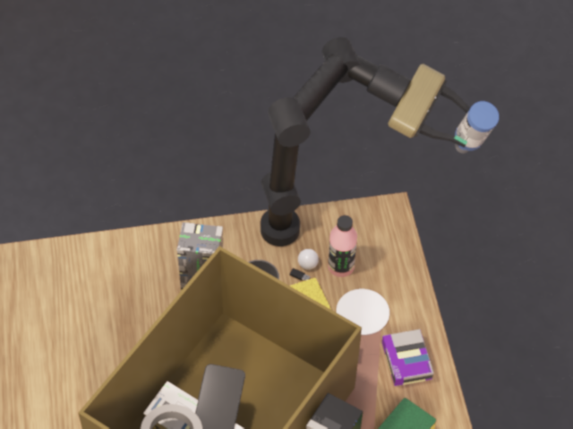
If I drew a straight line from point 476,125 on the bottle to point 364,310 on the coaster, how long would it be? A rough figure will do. 0.4 m
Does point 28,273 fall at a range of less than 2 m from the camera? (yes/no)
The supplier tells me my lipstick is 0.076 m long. no
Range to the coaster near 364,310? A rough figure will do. 2.5 m
